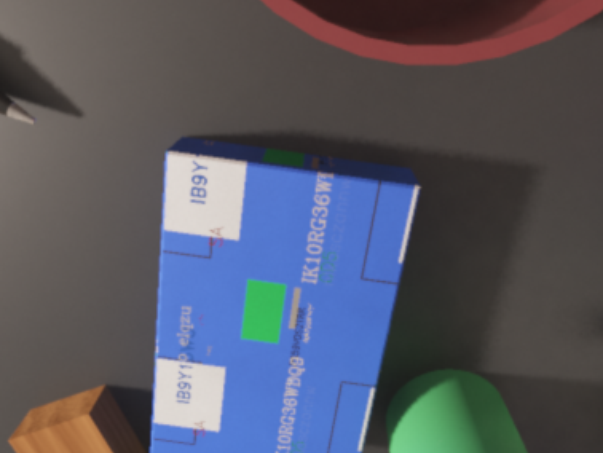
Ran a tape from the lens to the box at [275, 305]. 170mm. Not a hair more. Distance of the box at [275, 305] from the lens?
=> 170mm
